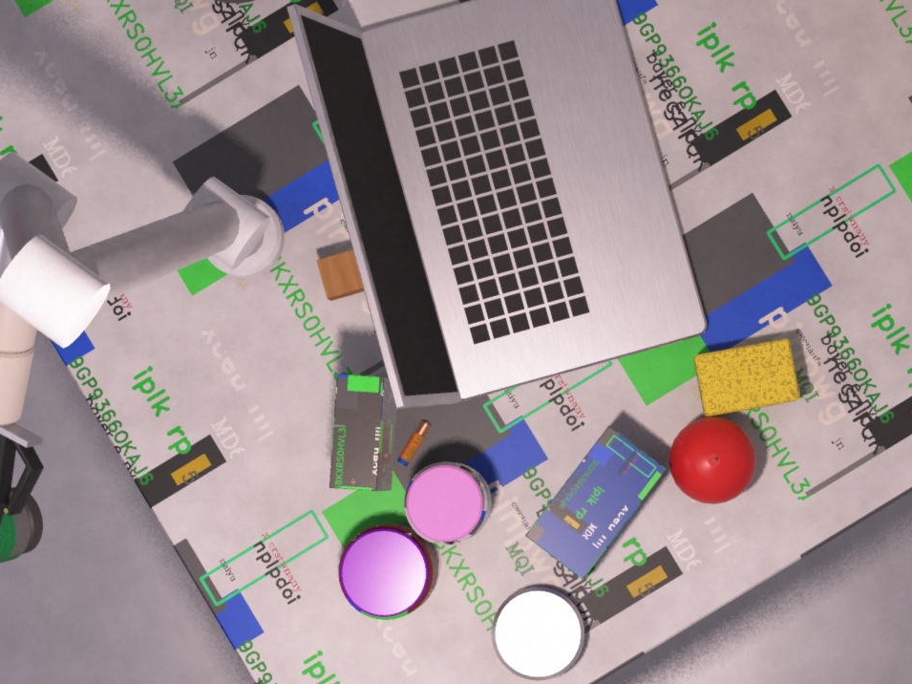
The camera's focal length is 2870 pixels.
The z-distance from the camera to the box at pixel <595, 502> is 2.58 m.
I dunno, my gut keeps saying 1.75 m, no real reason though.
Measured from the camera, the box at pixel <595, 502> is 2.58 m away.
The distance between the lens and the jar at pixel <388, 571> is 2.55 m.
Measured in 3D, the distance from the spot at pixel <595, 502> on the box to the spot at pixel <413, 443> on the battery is 0.19 m.
